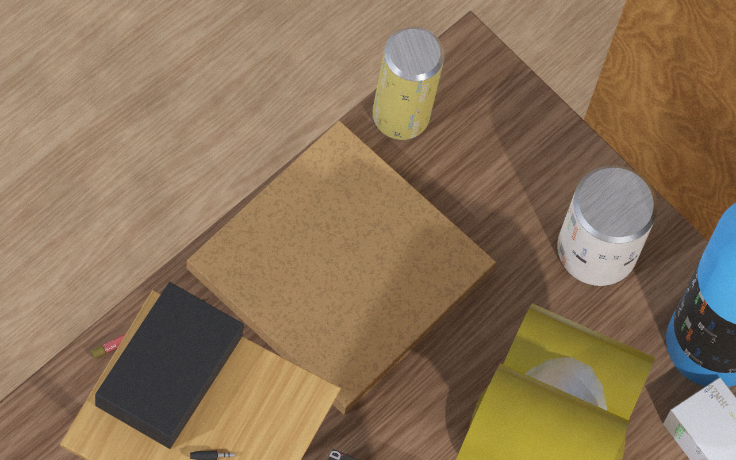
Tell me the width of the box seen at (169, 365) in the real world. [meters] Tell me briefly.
About 0.07 m across.
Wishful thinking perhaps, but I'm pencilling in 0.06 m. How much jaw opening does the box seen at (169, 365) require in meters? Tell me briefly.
Looks like 0.07 m.
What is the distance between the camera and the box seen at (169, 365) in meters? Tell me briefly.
Close to 2.39 m.
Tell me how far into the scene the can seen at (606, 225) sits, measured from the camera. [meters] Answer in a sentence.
I'd estimate 2.64 m.
